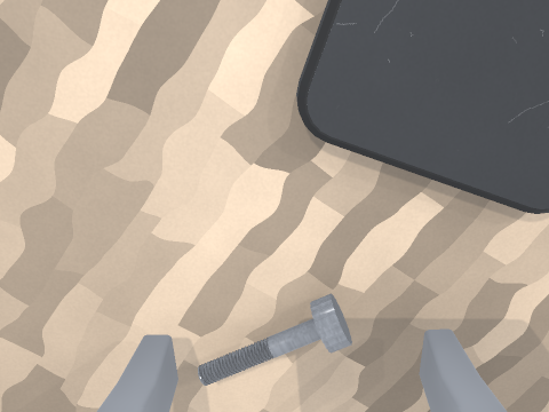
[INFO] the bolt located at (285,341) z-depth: 5.2 inches
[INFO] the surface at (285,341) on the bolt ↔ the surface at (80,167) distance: 2.7 inches
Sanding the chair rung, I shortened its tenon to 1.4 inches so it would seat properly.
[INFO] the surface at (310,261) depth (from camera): 5.3 inches
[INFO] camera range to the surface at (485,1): 4 inches
